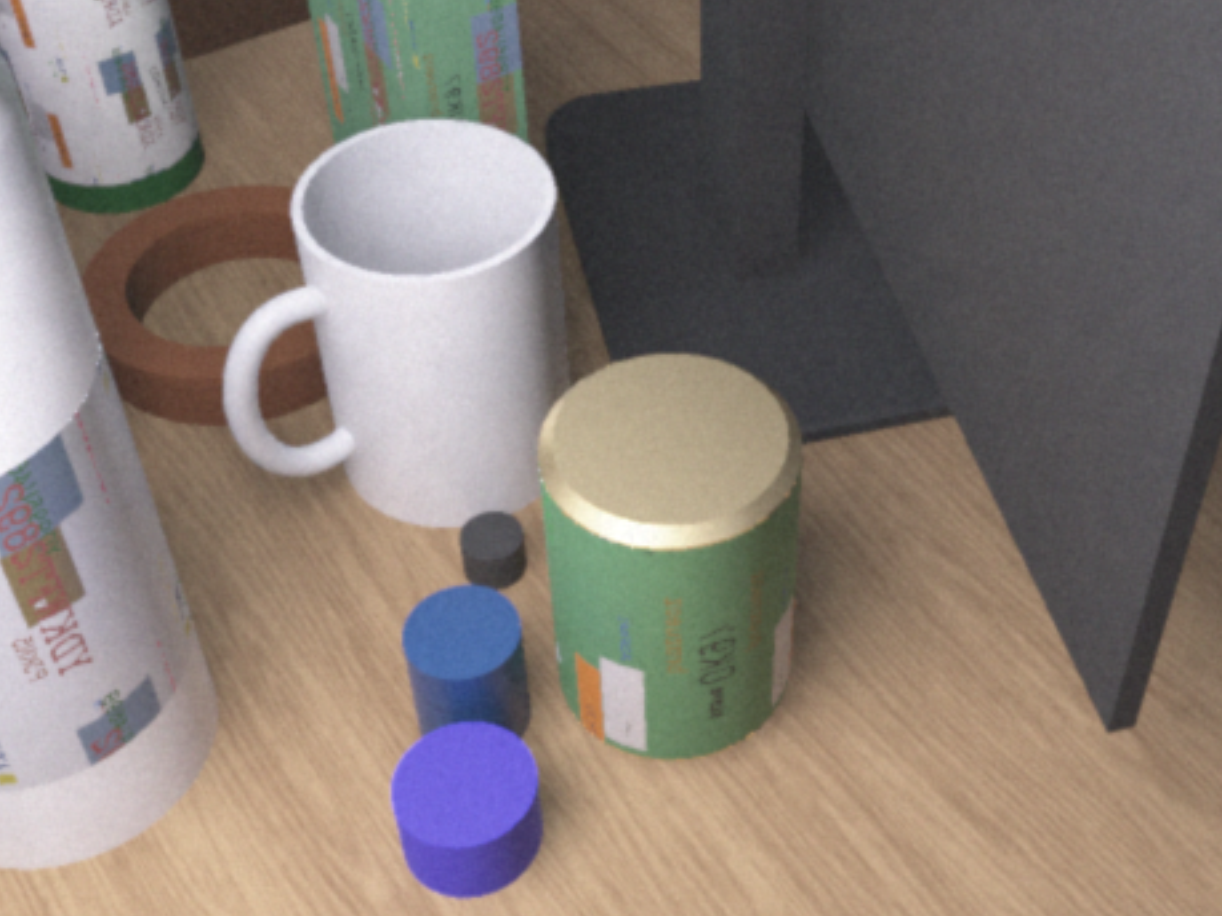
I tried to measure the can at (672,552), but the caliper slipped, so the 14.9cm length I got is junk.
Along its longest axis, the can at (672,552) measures 12.5cm.
